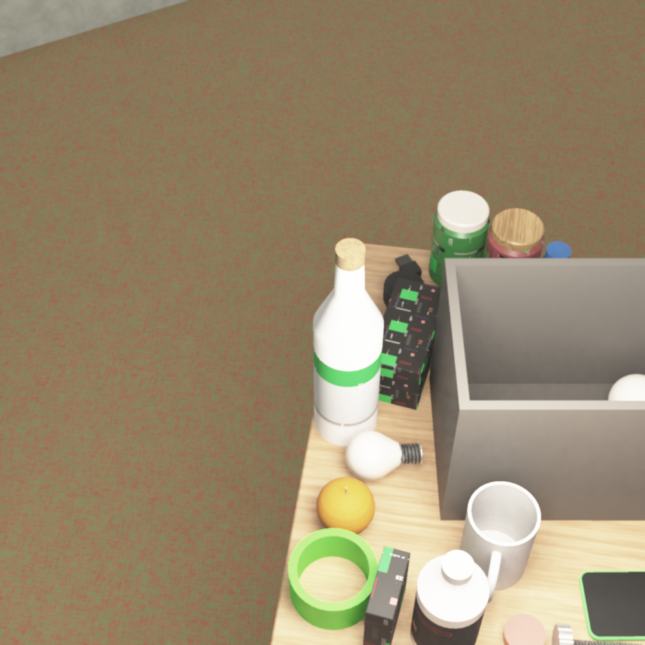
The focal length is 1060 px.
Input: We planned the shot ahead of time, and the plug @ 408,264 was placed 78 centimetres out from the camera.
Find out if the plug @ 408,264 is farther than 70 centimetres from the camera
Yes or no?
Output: Yes.
